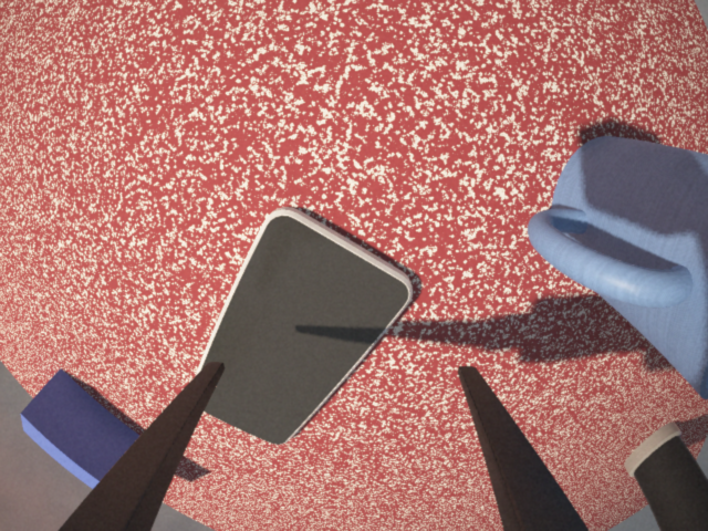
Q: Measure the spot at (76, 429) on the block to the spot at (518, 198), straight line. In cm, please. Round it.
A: roughly 36 centimetres
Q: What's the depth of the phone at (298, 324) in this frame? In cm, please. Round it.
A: roughly 15 centimetres
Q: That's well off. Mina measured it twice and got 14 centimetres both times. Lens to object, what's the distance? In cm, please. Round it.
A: 14 centimetres
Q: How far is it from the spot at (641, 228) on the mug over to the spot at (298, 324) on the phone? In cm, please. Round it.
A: roughly 14 centimetres
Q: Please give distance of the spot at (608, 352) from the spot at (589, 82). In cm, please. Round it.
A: roughly 16 centimetres
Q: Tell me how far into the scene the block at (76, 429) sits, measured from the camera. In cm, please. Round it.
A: roughly 16 centimetres
